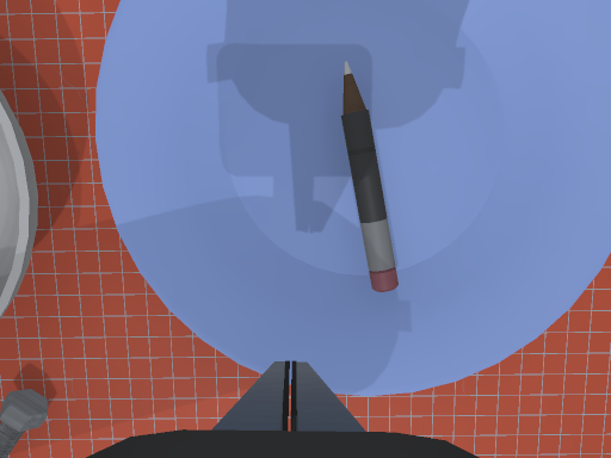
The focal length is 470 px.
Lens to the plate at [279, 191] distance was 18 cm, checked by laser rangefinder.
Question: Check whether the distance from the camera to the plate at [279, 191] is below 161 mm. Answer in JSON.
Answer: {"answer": false}

